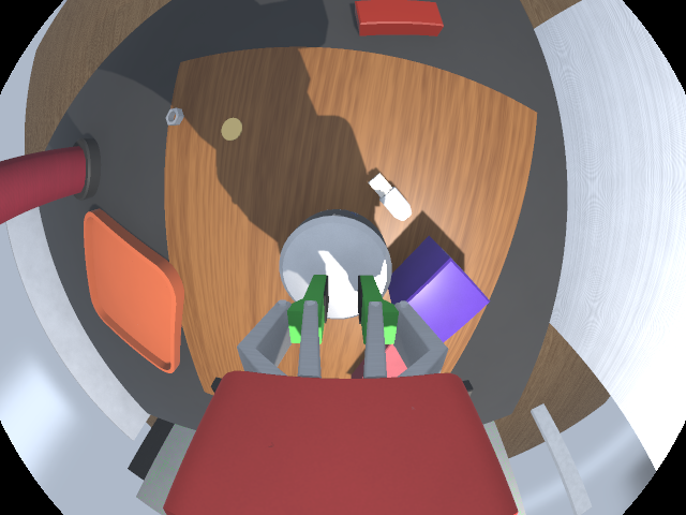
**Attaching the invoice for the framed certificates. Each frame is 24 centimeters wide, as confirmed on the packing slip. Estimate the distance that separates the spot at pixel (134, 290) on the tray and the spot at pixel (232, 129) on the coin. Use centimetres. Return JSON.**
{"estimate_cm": 25.9}

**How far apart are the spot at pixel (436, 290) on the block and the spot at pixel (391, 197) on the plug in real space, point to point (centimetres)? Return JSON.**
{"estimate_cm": 7.4}

